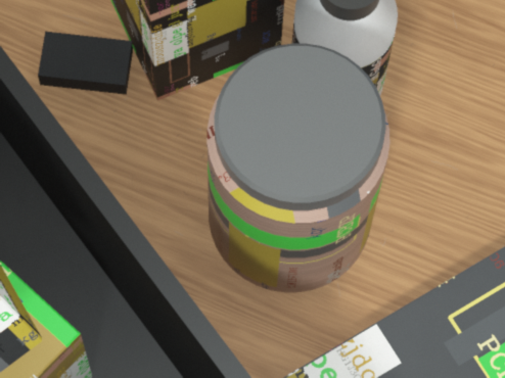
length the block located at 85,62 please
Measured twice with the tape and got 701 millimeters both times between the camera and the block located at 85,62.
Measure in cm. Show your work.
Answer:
Depth = 70.1 cm (your figure)
Edges: (40, 57), (130, 67)
Size in the image = sqrt((130 - 40)**2 + (67 - 57)**2) = 91 px
Focal length ~ 1830 px
Real size = depth * size in the image / focal length = 70.1 * 91 / 1830 = 3.5 cm
